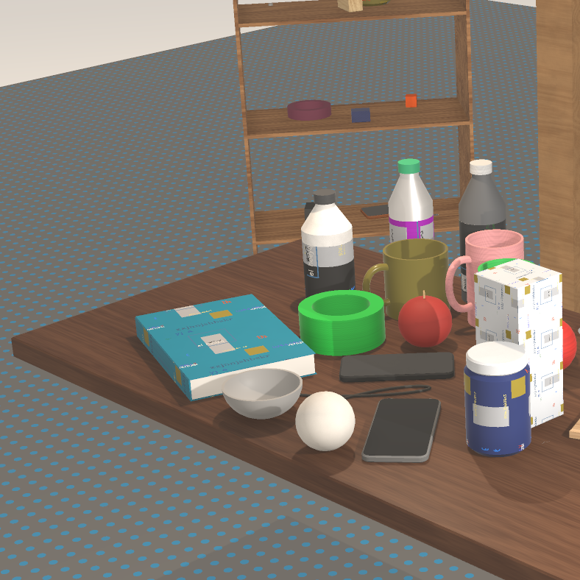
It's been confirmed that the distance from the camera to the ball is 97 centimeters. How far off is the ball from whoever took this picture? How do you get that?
Depth = 97.0 cm (as stated)
No estimate is needed, so the answer is 97.0 cm.
